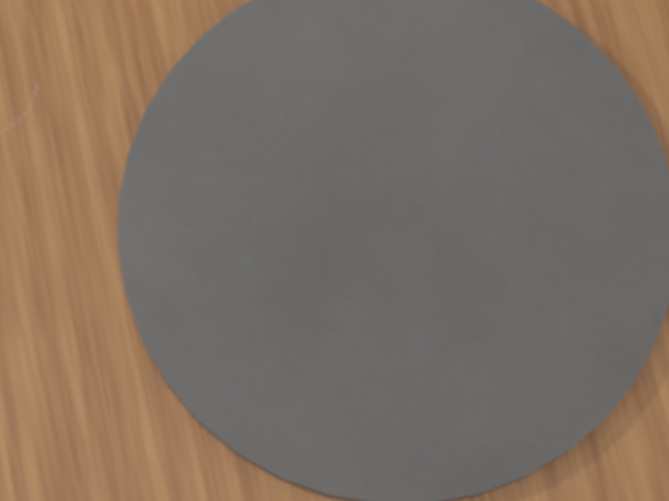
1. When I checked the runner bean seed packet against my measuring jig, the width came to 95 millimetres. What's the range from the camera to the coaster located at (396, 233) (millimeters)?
319 millimetres
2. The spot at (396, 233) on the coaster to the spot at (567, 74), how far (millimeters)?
44 millimetres
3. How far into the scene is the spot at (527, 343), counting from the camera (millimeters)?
315 millimetres
